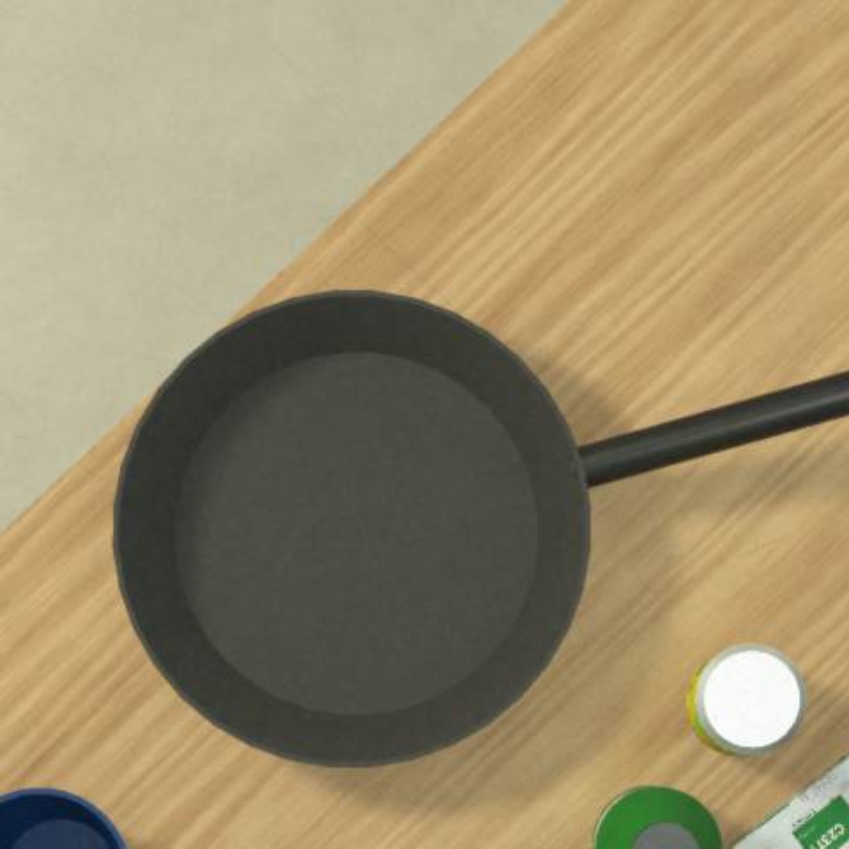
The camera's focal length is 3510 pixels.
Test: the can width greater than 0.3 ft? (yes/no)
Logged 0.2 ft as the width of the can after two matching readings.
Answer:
no
